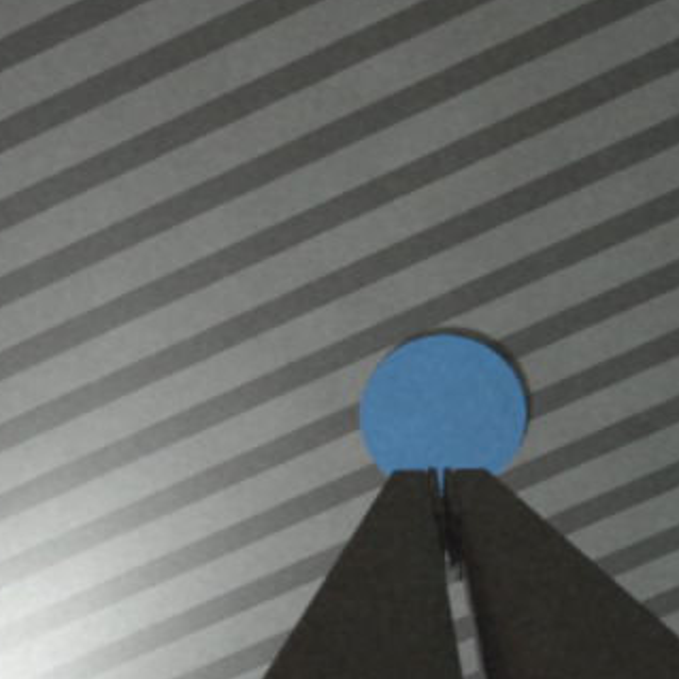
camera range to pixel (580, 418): 428 millimeters
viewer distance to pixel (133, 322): 431 millimeters
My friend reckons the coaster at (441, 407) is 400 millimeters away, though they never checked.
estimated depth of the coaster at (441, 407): 427 millimeters
